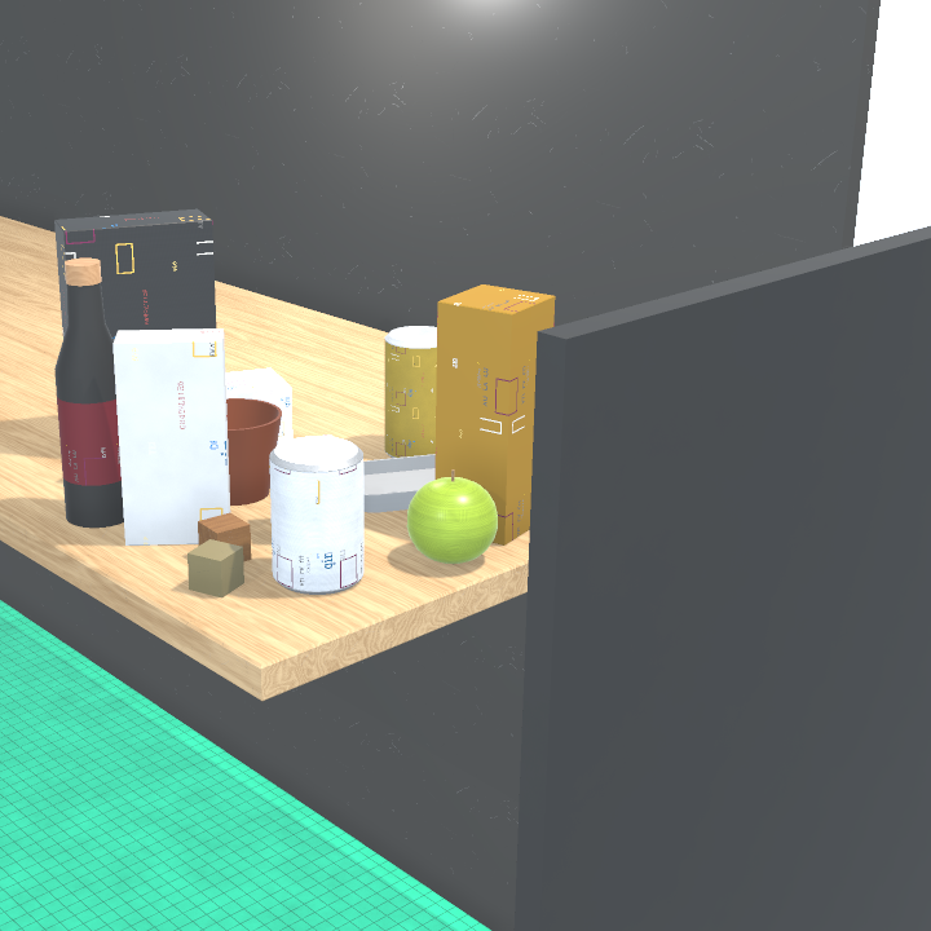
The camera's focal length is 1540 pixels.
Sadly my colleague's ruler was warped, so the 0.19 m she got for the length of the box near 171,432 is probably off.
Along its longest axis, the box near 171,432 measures 0.18 m.
